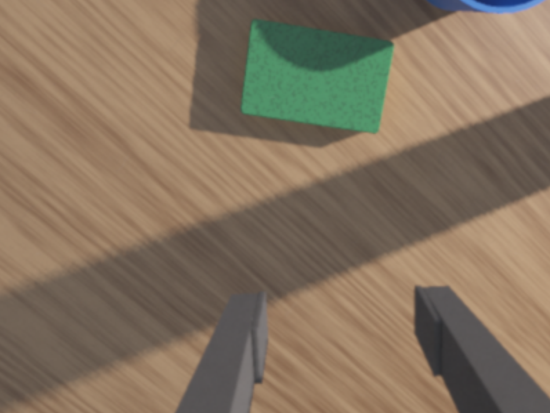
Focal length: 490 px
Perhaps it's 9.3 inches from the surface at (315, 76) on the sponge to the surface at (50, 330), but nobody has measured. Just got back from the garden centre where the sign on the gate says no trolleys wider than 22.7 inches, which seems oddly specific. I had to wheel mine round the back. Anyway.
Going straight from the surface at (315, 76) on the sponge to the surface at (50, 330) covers 11.2 inches.
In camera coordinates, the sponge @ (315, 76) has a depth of 12.8 inches.
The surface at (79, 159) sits 14.6 inches from the camera.
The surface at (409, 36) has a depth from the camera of 13.4 inches.
